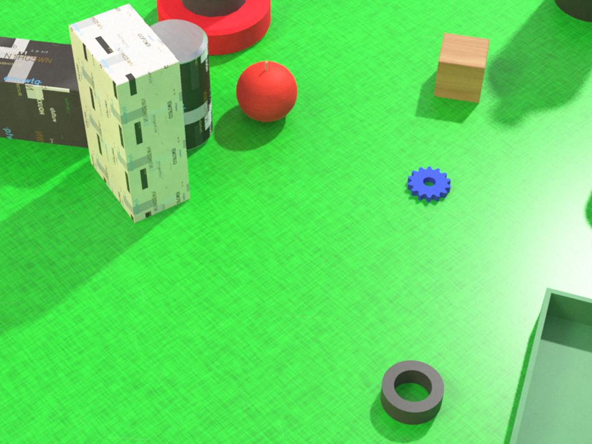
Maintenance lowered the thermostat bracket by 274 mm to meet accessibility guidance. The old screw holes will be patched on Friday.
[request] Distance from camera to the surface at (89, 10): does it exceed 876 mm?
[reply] yes
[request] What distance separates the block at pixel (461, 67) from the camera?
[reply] 1220 mm
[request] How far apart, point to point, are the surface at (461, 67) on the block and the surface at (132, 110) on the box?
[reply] 372 mm
